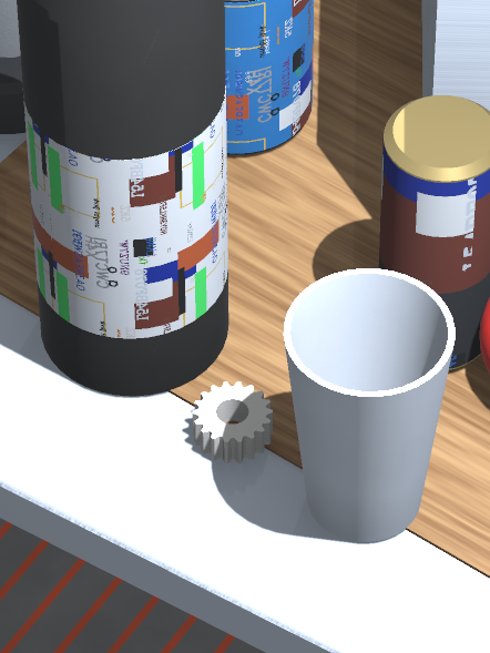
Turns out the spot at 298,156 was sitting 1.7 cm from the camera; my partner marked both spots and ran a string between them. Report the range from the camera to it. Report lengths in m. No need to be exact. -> Roughly 1.7 m. The 1.7 cm figure must have the wrong number or unit.
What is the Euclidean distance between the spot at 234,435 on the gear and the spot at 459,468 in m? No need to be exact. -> 0.1 m.
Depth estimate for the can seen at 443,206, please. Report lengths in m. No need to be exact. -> 1.5 m.
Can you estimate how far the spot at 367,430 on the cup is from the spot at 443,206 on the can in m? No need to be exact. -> 0.1 m.
